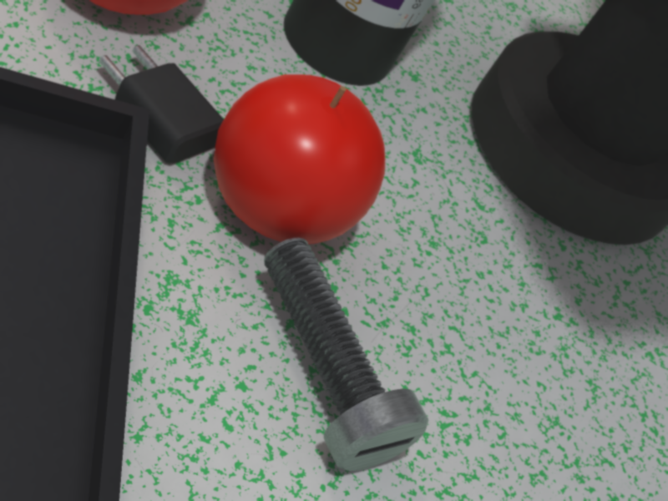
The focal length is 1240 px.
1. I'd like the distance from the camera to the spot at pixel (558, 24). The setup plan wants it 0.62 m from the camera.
0.729 m
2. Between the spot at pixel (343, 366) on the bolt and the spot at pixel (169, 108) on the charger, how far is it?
0.139 m
